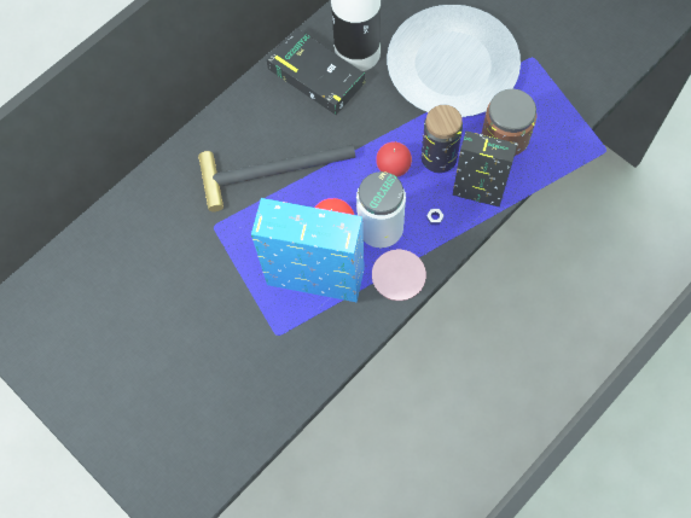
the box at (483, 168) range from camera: 152 cm
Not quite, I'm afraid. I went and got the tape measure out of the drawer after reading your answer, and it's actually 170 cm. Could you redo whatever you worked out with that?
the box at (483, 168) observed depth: 170 cm
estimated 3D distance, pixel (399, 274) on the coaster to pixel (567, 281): 107 cm
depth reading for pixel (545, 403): 256 cm
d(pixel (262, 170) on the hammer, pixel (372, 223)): 29 cm
